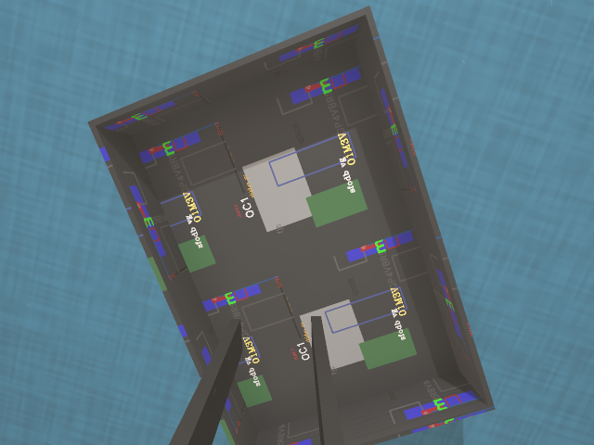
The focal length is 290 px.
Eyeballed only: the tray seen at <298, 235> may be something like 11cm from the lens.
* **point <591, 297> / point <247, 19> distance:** 35.4cm.
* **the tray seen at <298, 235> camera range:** 23.4cm.
